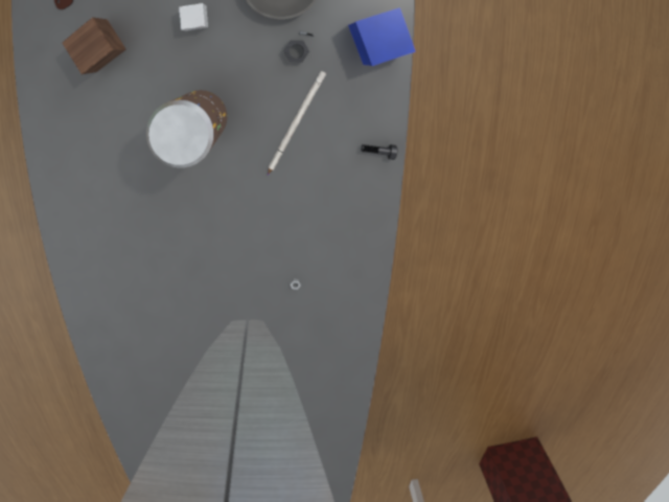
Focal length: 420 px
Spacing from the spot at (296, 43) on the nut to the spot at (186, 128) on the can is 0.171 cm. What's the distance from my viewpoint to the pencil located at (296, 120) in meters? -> 0.48 meters.
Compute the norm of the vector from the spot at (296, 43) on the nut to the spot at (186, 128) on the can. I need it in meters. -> I think there's been a mix-up: it looks like 0.171 meters, not 0.171 cm.
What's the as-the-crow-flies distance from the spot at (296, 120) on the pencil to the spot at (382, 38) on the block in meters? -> 0.142 meters.
